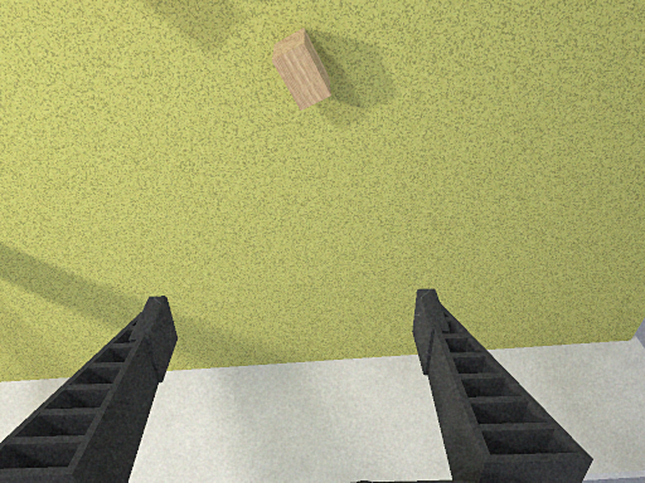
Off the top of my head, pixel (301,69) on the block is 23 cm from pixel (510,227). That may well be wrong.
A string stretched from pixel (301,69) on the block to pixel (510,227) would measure 31.9 cm.
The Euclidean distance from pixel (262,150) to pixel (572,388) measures 54.4 cm.
